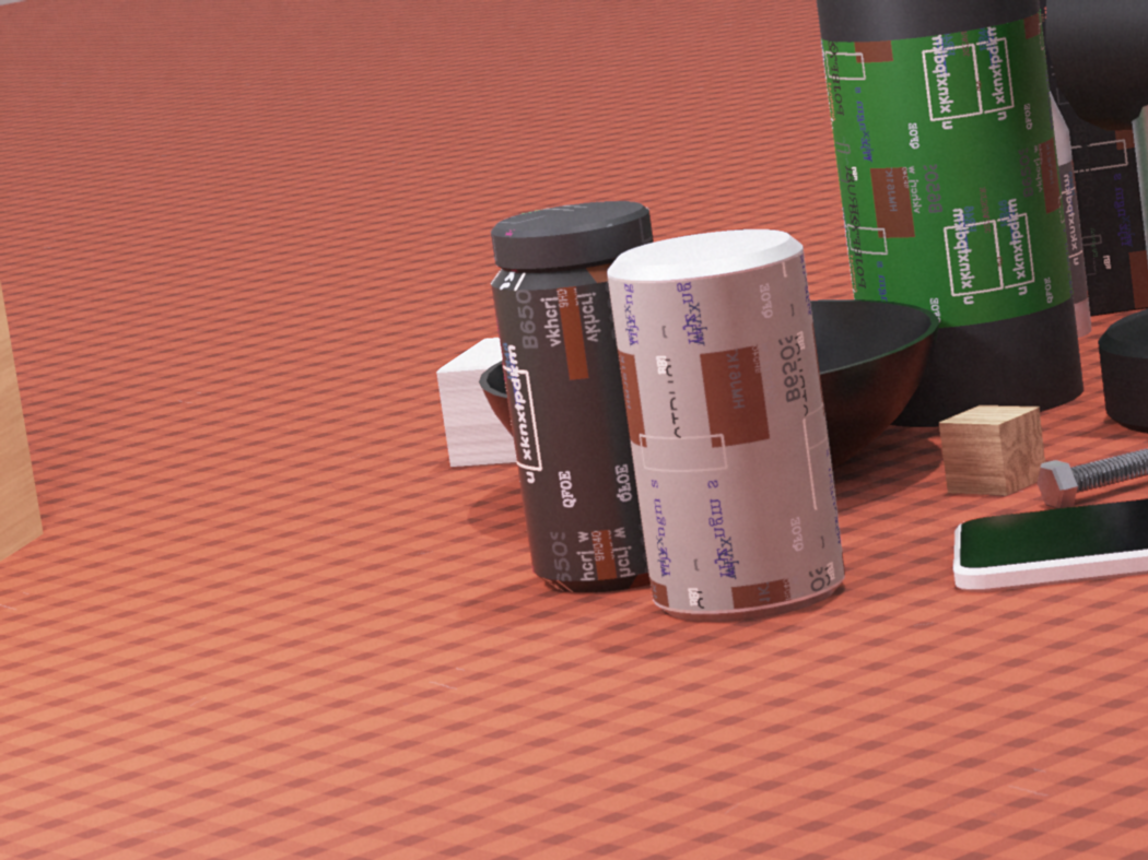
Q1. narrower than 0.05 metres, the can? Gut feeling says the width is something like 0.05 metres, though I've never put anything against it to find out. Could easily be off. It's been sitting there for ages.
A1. no

